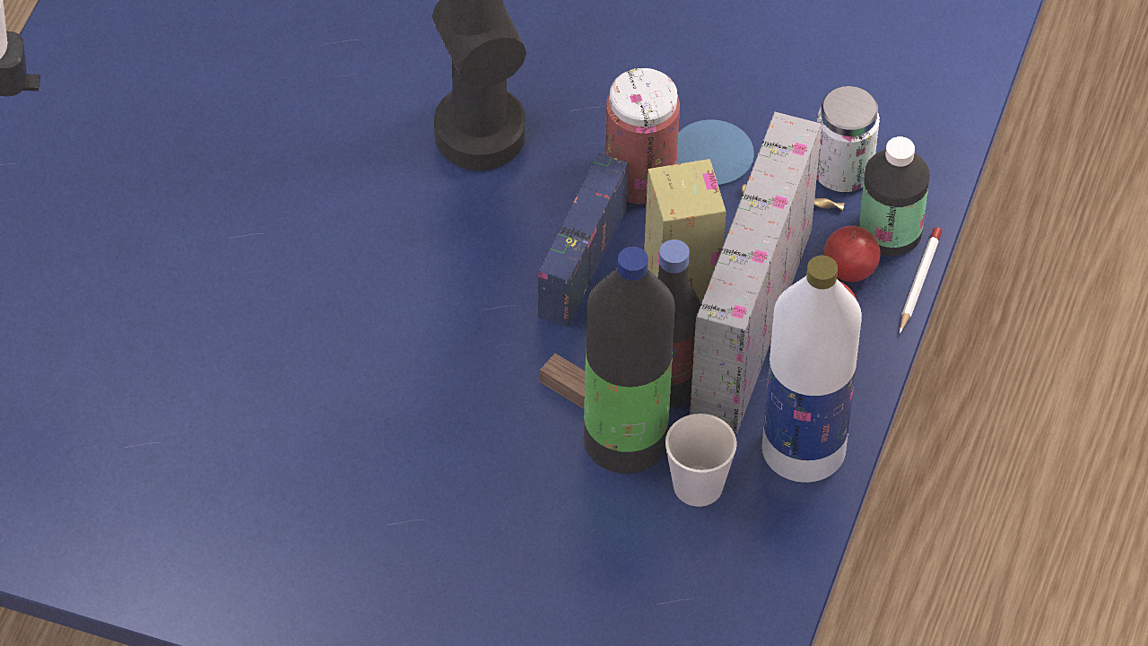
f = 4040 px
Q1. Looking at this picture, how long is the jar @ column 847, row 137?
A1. Around 0.12 m, longest side.

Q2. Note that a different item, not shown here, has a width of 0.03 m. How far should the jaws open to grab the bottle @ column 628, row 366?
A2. Just about 0.09 m.

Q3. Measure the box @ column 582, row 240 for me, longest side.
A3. around 0.19 m

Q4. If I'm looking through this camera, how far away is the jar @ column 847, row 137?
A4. It's roughly 4.35 m from the lens.

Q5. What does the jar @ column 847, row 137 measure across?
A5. Roughly 0.06 m.

